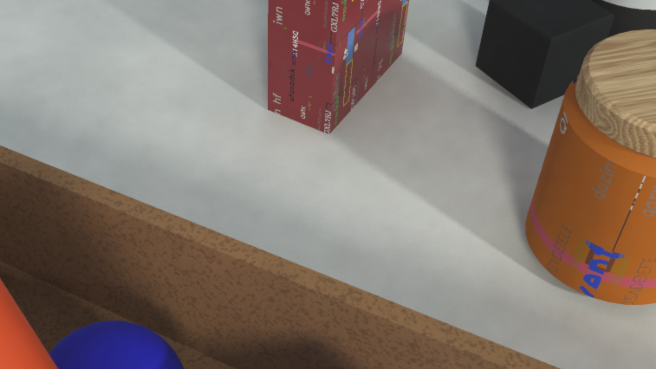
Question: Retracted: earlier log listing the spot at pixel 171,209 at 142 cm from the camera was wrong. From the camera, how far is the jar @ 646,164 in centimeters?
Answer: approximately 34 cm

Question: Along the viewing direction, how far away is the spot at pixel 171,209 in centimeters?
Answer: approximately 43 cm

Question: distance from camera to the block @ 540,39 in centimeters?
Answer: approximately 47 cm

